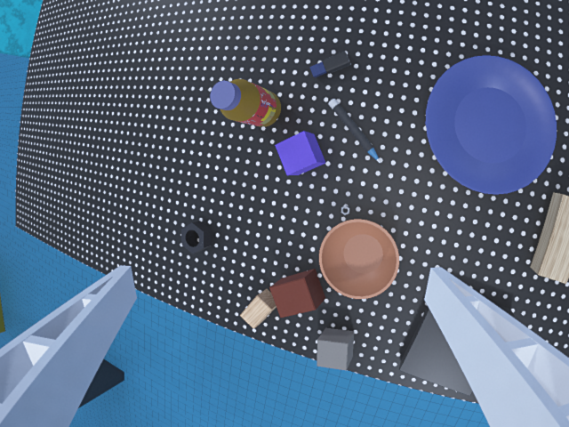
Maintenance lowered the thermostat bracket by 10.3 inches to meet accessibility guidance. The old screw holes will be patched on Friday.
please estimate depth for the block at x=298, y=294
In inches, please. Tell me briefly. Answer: The depth is 16.2 inches.
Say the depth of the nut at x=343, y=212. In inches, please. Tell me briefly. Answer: Estimated at 16.7 inches.
